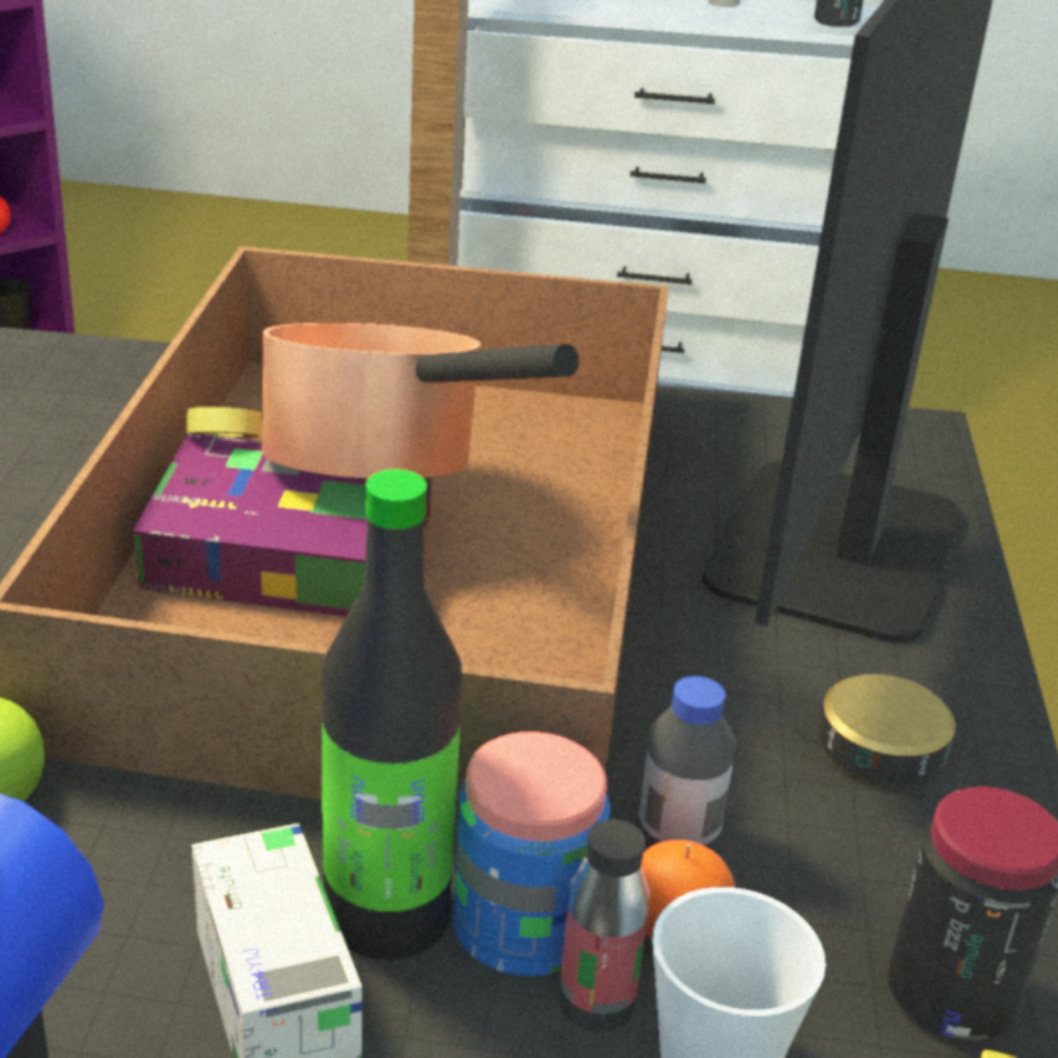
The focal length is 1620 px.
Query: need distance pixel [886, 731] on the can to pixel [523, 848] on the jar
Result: Just about 323mm.
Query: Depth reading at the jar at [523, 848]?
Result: Estimated at 880mm.
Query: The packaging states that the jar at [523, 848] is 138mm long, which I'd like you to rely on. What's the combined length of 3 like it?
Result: That would be 414mm.
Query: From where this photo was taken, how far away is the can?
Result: It's 1072mm away.
